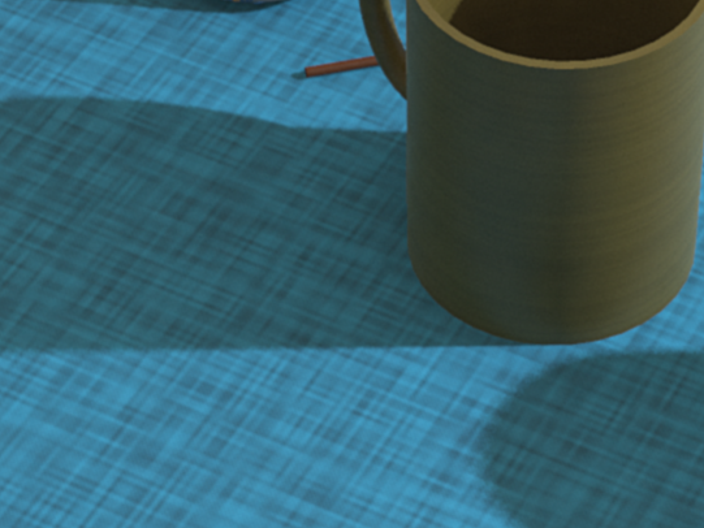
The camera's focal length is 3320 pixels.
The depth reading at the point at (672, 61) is 0.942 metres.
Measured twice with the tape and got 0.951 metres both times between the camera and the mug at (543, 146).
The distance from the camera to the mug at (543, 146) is 0.951 metres.
